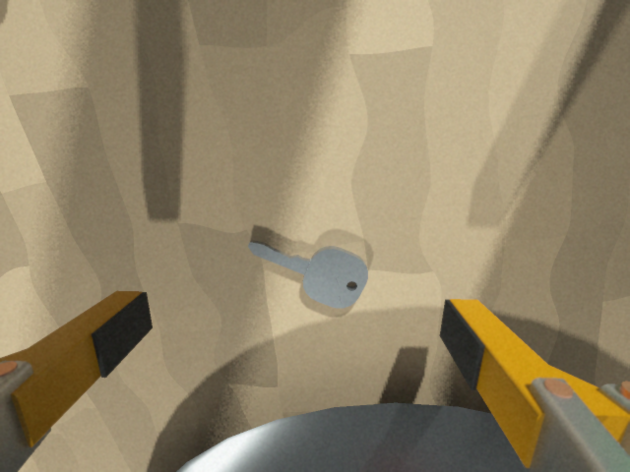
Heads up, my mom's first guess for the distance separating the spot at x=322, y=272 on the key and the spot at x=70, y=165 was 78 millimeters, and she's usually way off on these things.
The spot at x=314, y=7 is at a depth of 92 millimeters.
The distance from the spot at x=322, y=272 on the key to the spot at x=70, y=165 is 98 millimeters.
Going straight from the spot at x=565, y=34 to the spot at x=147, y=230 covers 152 millimeters.
